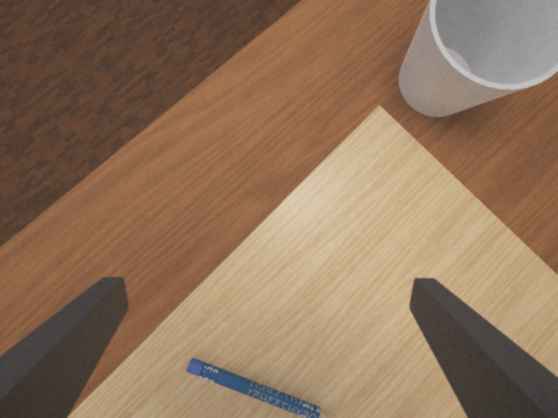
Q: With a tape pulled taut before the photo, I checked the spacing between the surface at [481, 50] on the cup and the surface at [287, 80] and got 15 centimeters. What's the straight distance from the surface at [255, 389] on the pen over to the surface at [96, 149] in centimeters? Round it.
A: Around 95 centimeters.
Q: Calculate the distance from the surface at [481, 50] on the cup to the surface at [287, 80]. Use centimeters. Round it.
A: 15 centimeters.
